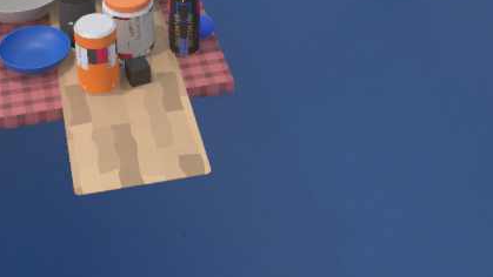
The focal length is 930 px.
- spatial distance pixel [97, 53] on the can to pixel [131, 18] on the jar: 0.3 feet
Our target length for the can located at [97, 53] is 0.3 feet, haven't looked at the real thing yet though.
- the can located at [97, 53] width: 0.2 feet
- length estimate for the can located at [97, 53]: 0.4 feet
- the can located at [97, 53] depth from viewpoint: 4.8 feet
